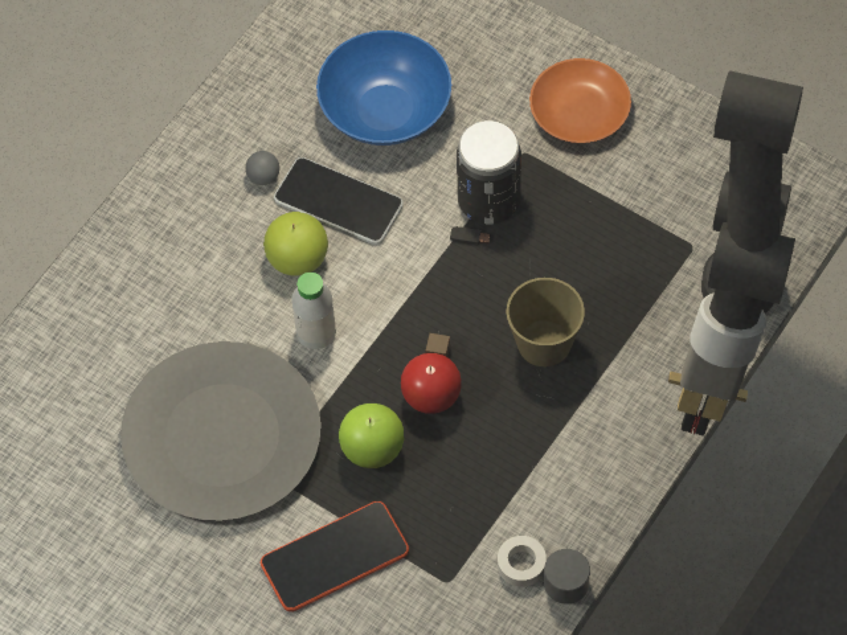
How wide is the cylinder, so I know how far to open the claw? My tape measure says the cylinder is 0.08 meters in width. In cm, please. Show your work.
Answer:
Actual size ≈ 8.0 cm (given)
Answer: 8.0 cm
